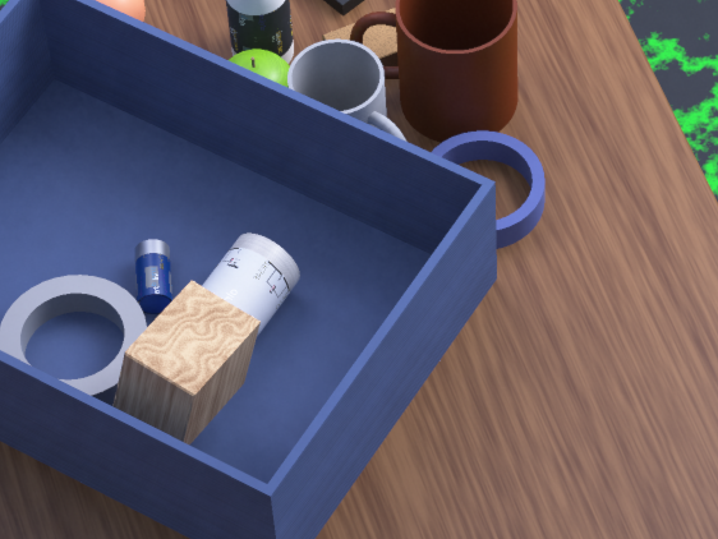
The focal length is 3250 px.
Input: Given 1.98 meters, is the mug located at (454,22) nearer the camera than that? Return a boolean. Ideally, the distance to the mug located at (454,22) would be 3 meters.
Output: false
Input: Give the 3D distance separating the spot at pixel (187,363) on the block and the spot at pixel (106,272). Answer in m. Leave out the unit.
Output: 0.21
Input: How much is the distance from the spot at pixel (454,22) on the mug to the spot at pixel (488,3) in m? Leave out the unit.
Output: 0.04
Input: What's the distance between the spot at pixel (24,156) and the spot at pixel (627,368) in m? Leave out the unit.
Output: 0.5
